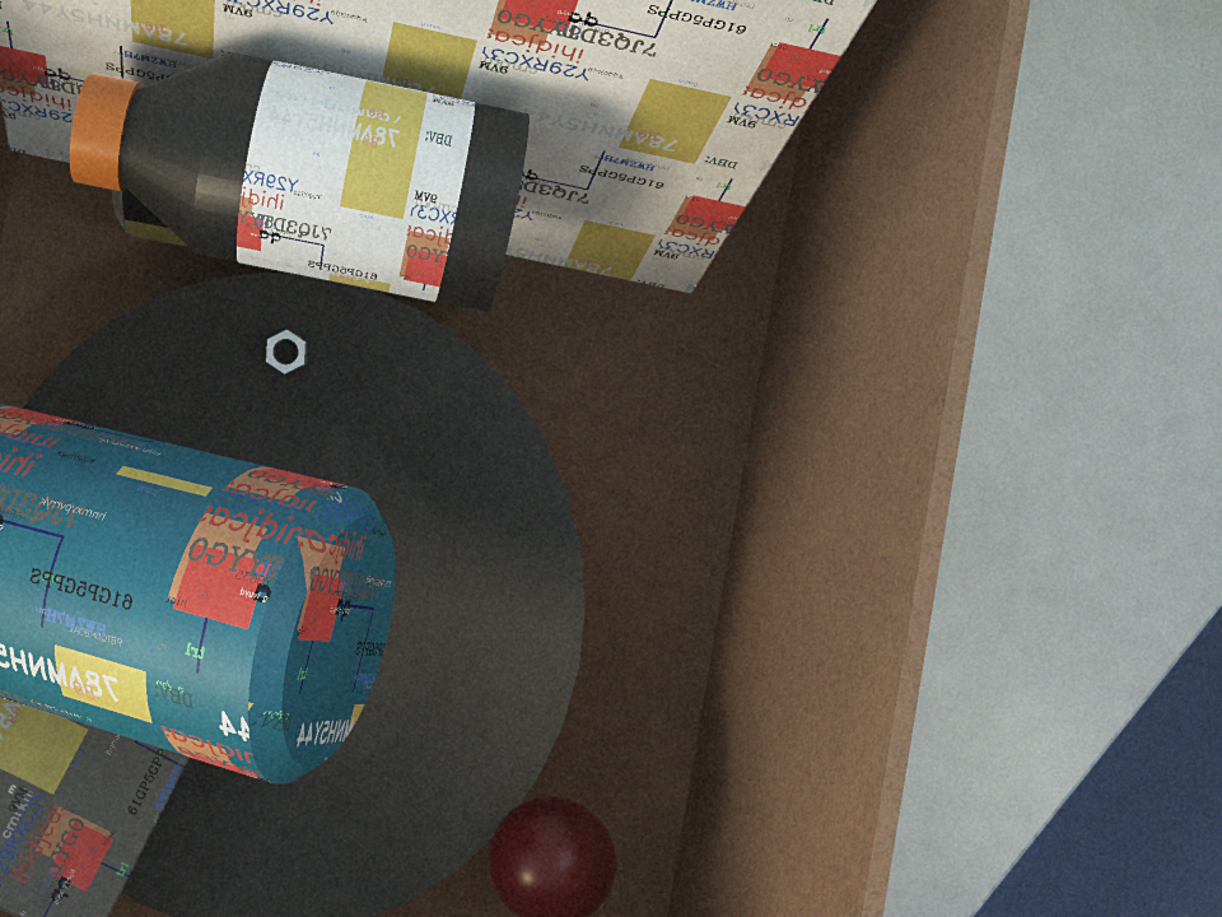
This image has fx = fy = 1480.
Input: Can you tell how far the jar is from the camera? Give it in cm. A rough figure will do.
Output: 36 cm.
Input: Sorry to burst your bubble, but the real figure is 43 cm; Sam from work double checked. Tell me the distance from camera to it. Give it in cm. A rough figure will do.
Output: 43 cm.
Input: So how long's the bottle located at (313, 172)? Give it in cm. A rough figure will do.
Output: 14 cm.
